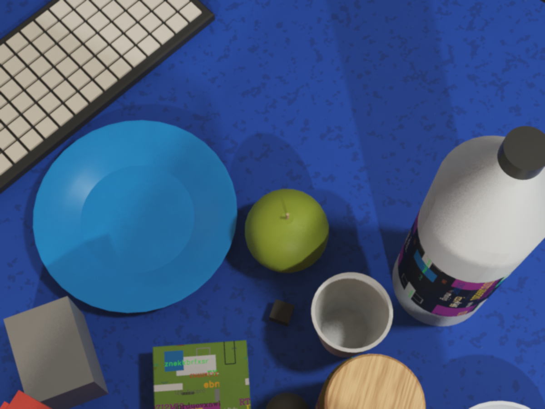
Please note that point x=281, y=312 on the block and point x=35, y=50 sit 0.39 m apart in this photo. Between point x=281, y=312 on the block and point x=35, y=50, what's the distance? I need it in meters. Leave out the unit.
0.39
